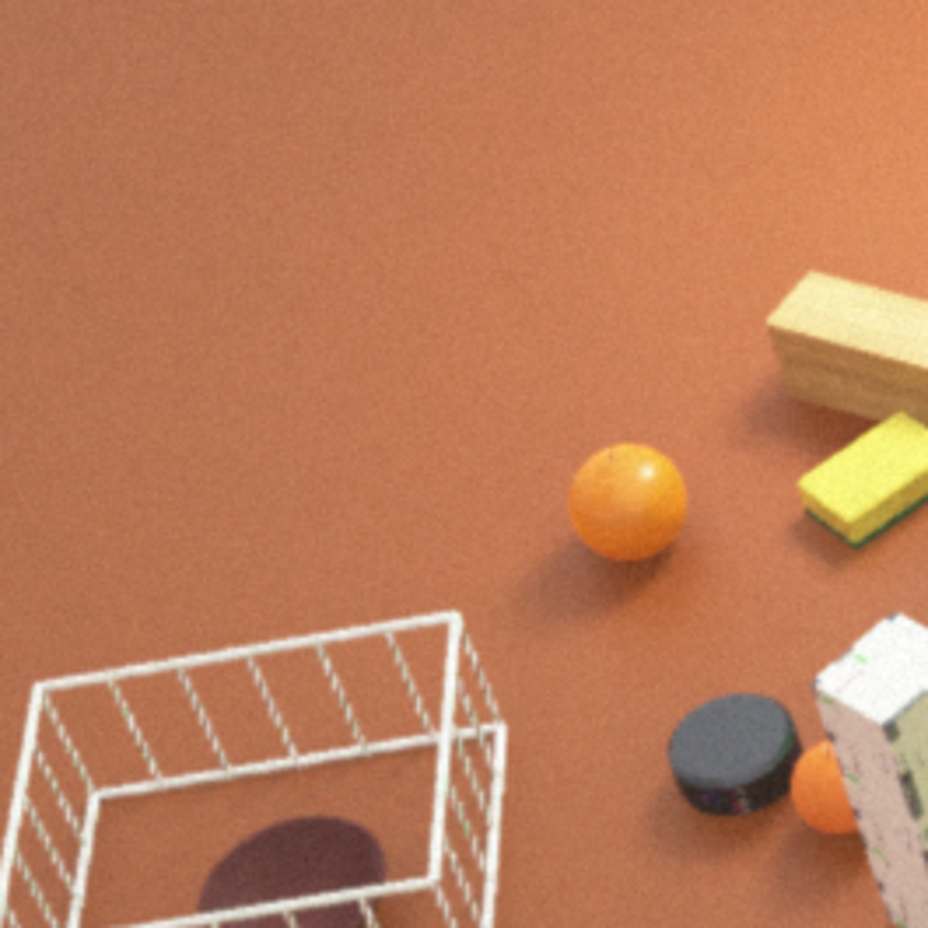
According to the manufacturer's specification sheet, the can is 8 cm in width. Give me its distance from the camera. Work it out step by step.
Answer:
Real size = 8.0 cm, as given
Edges: (673, 775), (796, 734)
Size in pixels = √((796 - 673)² + (775 - 734)²) = 130 px
Focal length ≈ 4220 px
Distance from the camera = focal length · real size / size in pixels = 4220 · 8.0 / 130 = 259.7 cm
